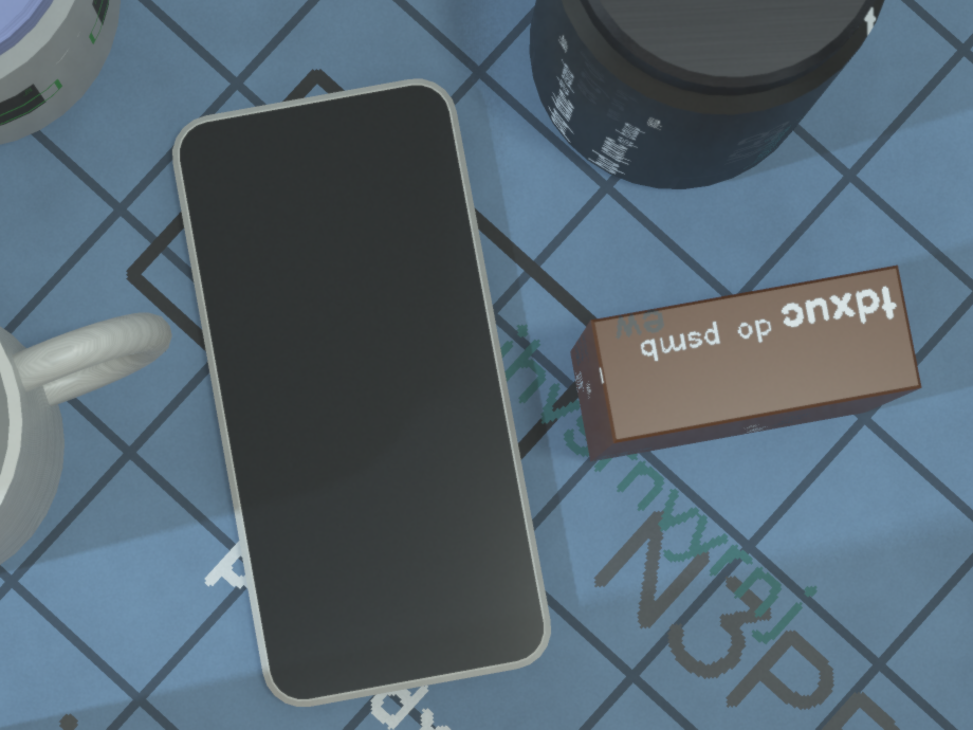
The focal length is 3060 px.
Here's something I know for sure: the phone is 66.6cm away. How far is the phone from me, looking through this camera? 66.6cm
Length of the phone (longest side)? ~13.1cm
